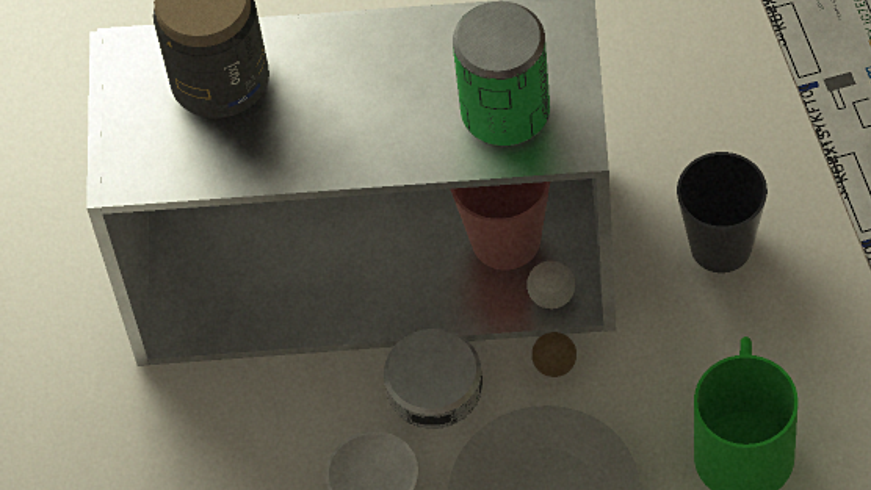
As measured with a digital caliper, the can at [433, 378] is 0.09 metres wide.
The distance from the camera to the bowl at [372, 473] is 2.91 metres.
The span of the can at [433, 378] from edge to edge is 0.09 metres.
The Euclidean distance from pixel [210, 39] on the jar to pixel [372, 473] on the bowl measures 0.47 metres.
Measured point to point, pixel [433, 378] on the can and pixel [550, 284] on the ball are 0.14 metres apart.
